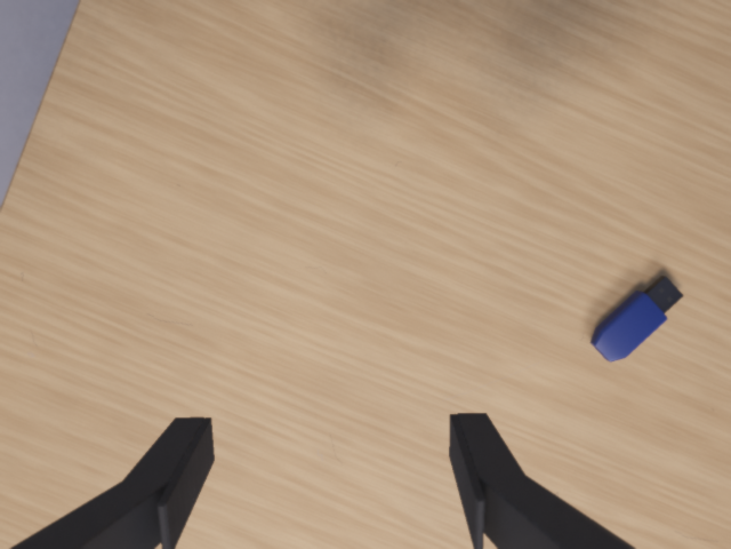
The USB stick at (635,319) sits 11 in from the camera.
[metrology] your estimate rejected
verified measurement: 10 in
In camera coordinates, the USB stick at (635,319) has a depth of 10 in.
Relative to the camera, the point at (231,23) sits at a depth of 10 in.
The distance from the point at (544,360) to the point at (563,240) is 2 in.
